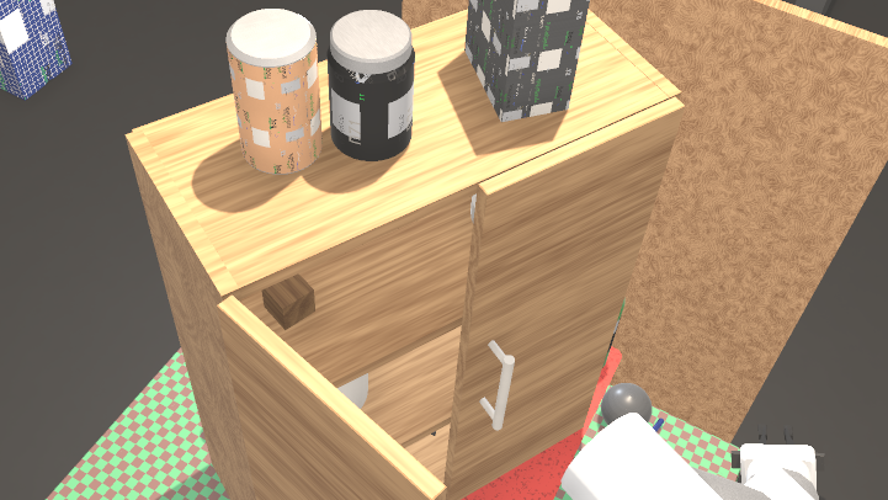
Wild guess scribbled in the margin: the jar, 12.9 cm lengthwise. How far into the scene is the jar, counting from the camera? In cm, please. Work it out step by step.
True size ≈ 12.1 cm
Opposite edges: (371, 10), (371, 160)
Size in pixels = 160 − 10 = 150 px
Focal length ≈ 1000 px
Distance = focal length × true size / size in pixels = 1000 × 12.1 / 150 = 80.7 cm
